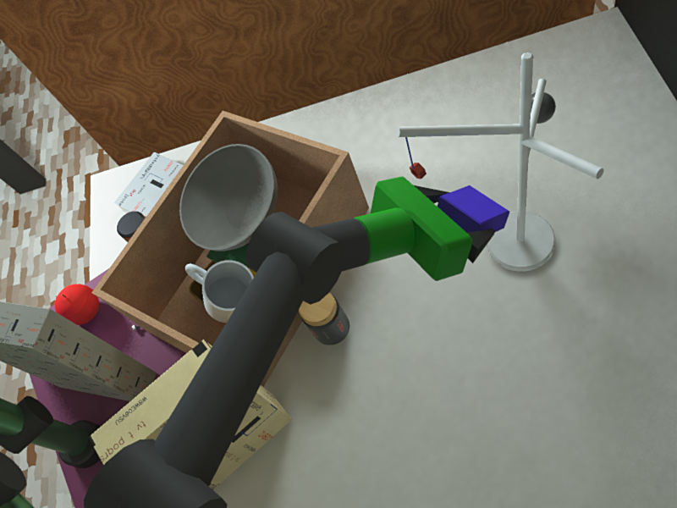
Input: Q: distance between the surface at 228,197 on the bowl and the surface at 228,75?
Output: ~41.2 cm.
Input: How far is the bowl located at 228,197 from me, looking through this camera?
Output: ~105.2 cm.
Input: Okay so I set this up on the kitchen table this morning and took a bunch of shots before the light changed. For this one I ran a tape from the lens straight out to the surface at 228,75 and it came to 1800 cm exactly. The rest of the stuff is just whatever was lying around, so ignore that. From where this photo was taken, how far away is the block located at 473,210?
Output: ~69.4 cm.
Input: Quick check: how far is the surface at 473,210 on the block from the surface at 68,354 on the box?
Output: ~58.6 cm.
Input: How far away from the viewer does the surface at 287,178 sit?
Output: ~118 cm.
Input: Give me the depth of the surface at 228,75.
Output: About 134.2 cm, going by the photo. Is 1800 cm a typo?
